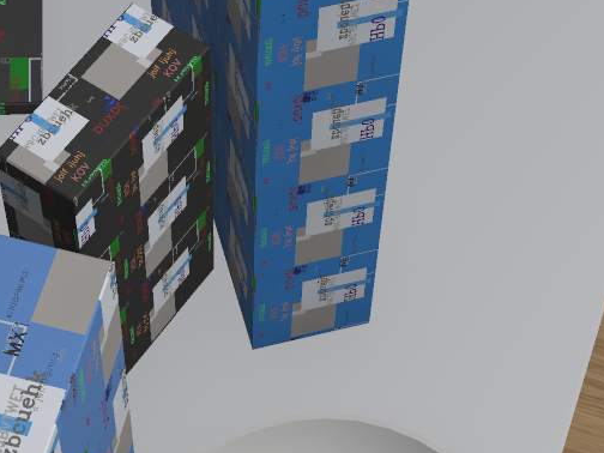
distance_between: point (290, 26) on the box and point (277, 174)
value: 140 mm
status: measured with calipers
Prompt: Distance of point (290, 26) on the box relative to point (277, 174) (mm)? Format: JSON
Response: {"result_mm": 140}

